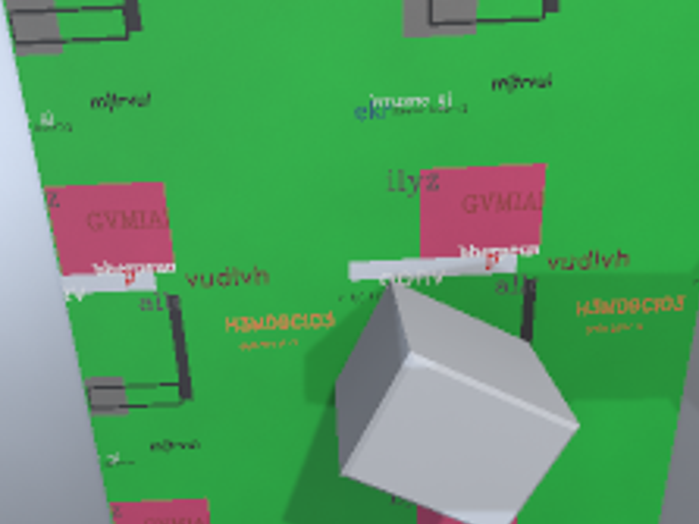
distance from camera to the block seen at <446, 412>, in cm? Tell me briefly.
15.8cm, roughly.
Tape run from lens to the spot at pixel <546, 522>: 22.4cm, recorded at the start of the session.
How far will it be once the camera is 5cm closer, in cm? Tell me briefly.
That comes to 17.4cm.
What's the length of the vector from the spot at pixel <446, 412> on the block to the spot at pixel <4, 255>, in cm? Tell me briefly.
I get 12.4cm.
